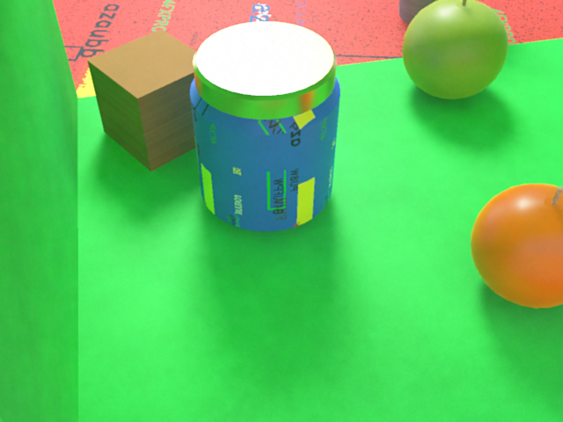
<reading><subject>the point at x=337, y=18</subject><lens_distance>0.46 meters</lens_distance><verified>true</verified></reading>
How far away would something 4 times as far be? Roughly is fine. Going by the figure you gave, it's 1.84 meters.
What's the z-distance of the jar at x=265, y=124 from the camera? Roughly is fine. 0.25 meters from the camera.
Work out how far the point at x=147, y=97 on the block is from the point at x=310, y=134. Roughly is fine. It comes to 0.09 meters.
